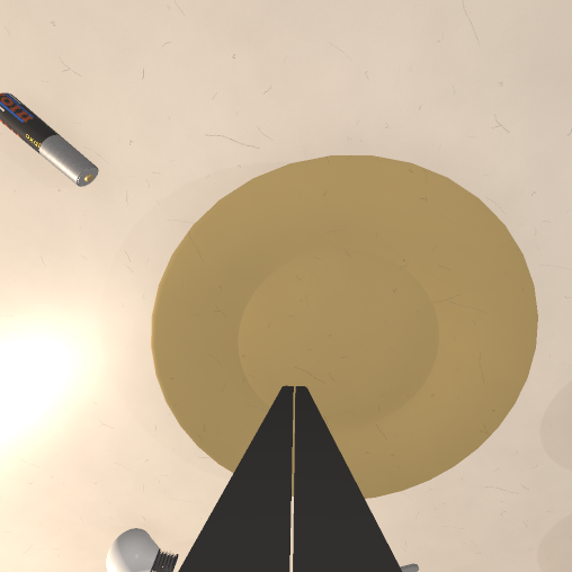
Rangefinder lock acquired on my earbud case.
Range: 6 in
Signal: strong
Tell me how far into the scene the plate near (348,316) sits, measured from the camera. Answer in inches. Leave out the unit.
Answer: 7.6
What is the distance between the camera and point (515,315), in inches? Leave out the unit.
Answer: 6.8
